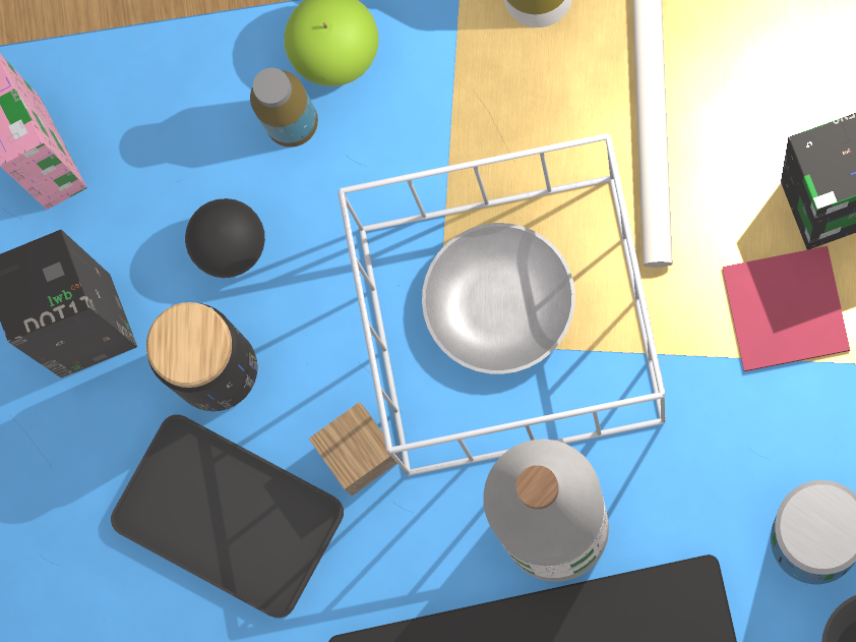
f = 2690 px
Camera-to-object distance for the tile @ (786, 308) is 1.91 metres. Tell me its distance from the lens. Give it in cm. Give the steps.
Distance ≈ 191.0 cm (from the question)
There's nothing to calculate: the depth is 191.0 cm.
